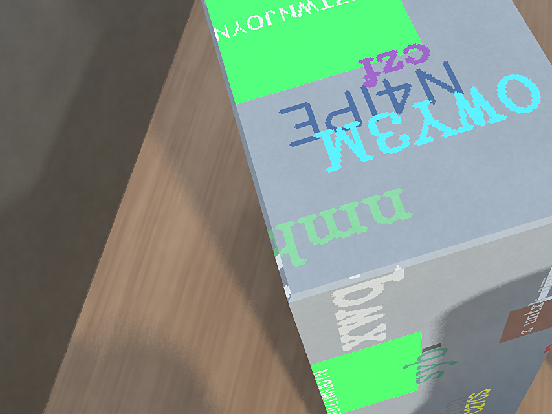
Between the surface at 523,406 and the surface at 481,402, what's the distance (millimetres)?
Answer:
about 135 millimetres
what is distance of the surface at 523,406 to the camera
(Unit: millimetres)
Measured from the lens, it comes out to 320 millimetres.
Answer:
320 millimetres
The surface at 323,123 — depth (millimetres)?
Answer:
about 124 millimetres
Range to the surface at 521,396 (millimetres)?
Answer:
about 205 millimetres
